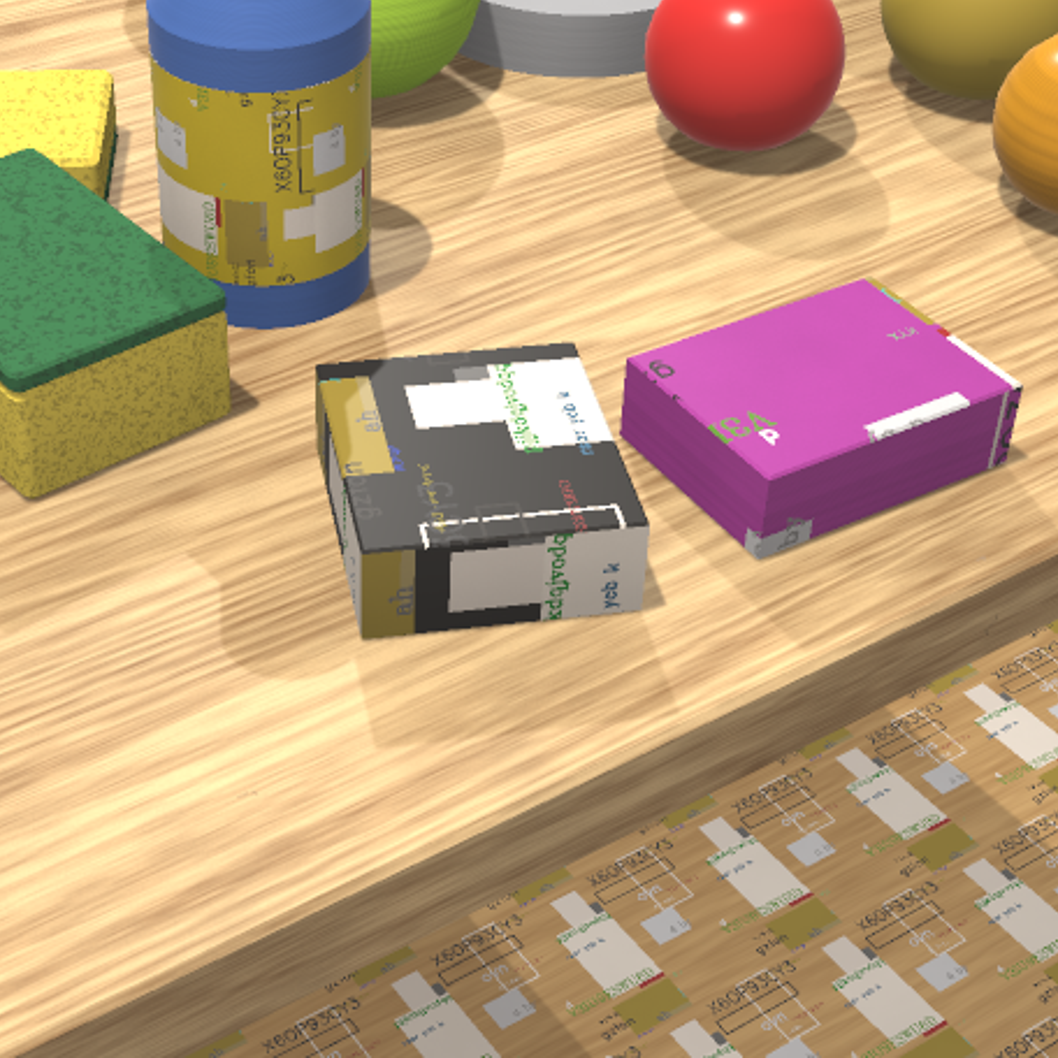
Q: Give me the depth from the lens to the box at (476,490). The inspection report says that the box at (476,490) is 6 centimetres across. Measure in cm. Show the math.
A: Actual span = 6.0 cm, as given
Edge pixels: (329, 503), (627, 471)
Apparent span = √((627 - 329)² + (503 - 471)²) = 300 px
Focal length ≈ 2140 px
Distance from the camera = focal length · actual span / apparent span = 2140 · 6.0 / 300 = 42.8 cm
